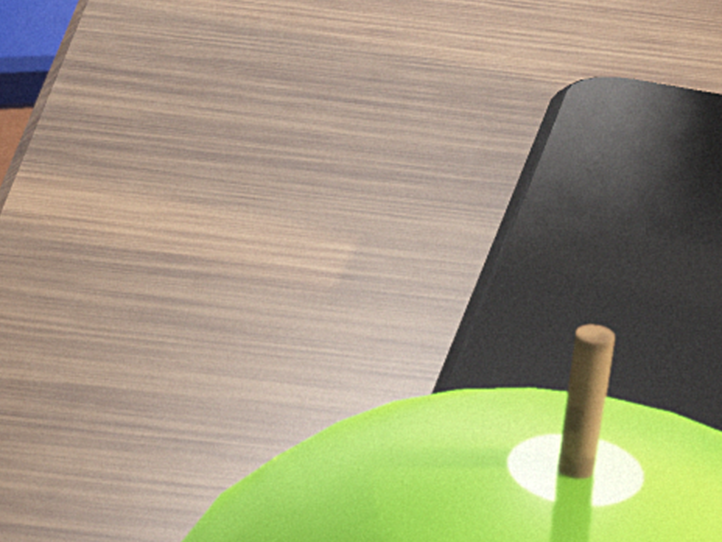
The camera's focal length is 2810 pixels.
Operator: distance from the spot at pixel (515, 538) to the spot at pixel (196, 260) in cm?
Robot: 15.8 cm.
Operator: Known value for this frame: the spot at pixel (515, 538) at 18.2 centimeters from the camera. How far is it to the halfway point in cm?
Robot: 9.1 cm.
